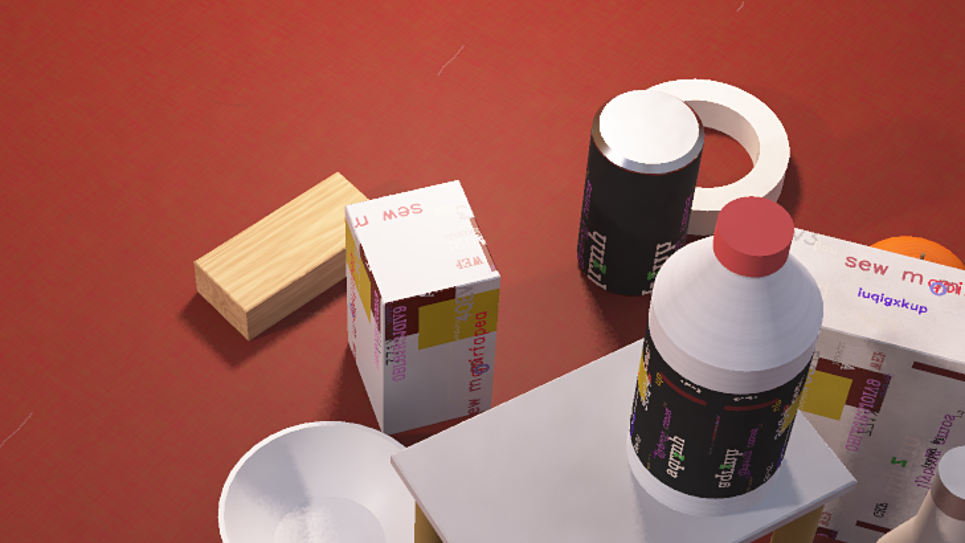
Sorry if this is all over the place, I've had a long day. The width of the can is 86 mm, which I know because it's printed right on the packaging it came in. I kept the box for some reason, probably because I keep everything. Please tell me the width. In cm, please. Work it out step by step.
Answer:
Real size ≈ 8.6 cm (your figure)
There's nothing to calculate: the width is 8.6 cm.
